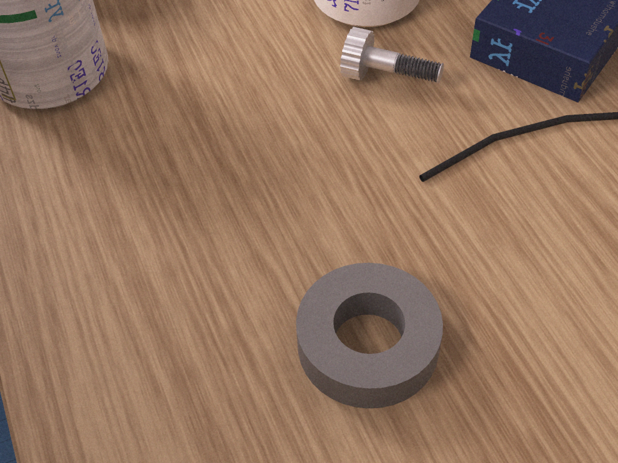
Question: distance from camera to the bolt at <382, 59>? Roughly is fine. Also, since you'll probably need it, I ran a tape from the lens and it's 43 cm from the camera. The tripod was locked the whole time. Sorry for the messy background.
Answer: 43 cm.

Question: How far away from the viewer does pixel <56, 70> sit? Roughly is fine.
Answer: 42 cm.

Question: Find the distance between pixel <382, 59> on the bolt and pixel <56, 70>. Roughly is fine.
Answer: 15 cm.

